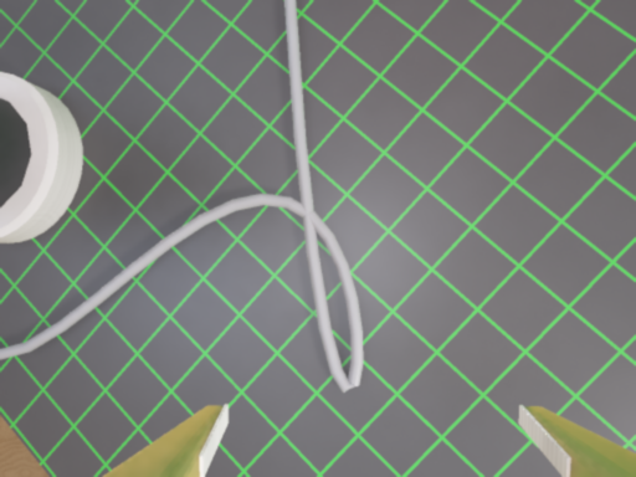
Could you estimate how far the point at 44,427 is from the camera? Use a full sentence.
The camera is separated from the point at 44,427 by 227 mm.
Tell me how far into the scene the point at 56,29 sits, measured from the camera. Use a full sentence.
The range from the camera to the point at 56,29 is 241 mm.
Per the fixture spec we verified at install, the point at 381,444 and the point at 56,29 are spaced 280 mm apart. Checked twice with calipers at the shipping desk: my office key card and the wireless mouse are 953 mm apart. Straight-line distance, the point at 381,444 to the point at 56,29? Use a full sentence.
As the crow flies, the point at 381,444 to the point at 56,29 is 280 mm.
